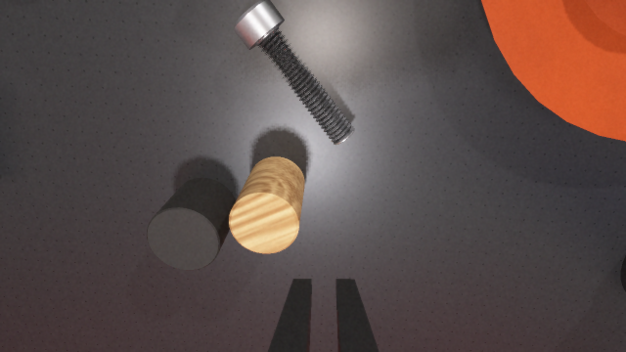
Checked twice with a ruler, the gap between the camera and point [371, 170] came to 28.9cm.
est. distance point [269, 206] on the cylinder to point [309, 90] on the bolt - 8.4cm
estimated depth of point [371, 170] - 28.9cm
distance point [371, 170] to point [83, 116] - 23.3cm
